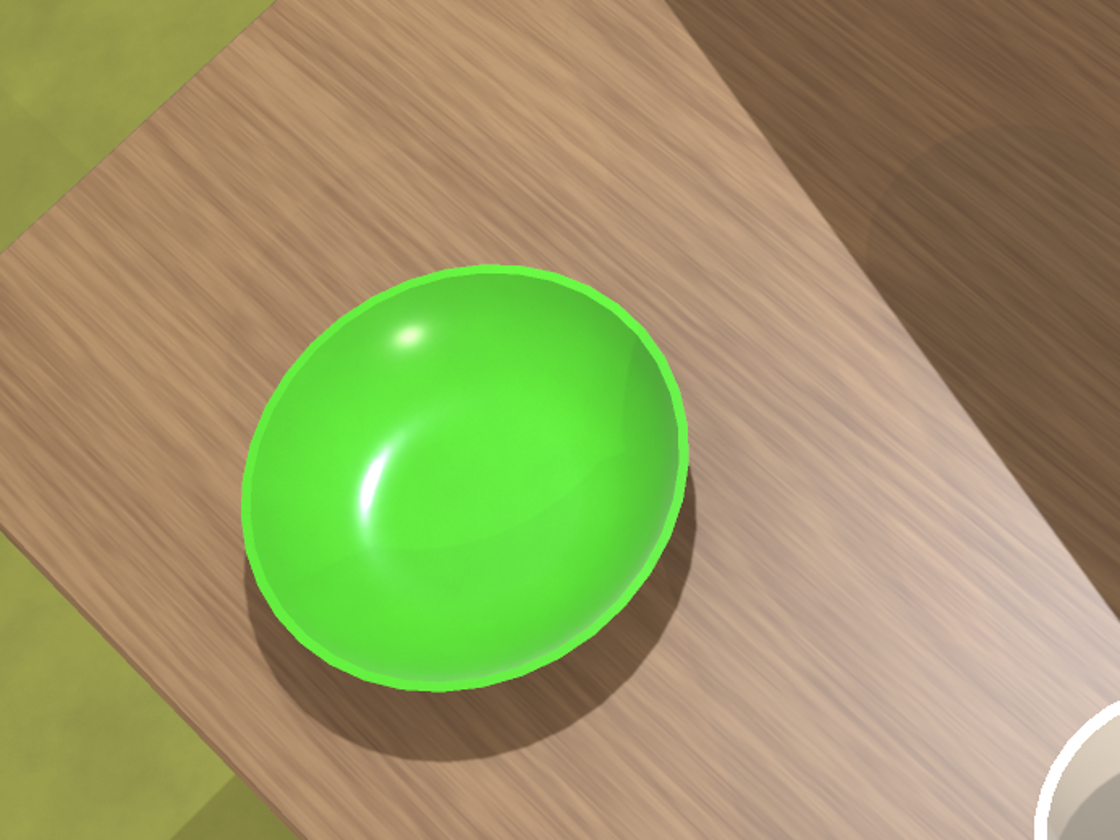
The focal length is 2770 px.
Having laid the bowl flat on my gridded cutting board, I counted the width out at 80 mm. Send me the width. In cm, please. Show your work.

Real span = 8.0 cm (given)
There's nothing to calculate: the width is 8.0 cm.
